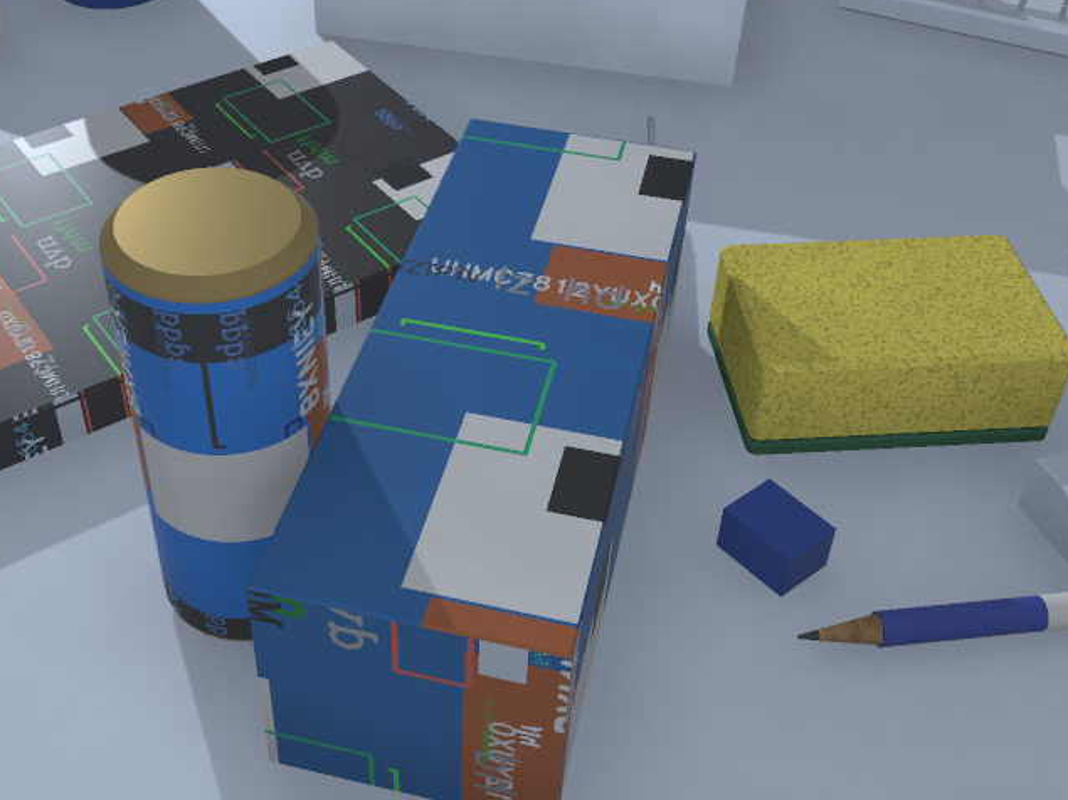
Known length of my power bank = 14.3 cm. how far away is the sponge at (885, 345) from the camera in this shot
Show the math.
Actual size ≈ 11.5 cm
Edges: (713, 351), (1066, 334)
Size in pixels = √((1066 - 713)² + (351 - 334)²) = 353 px
Focal length ≈ 1420 px
Distance from the camera = focal length · actual size / size in pixels = 1420 · 11.5 / 353 = 46.3 cm
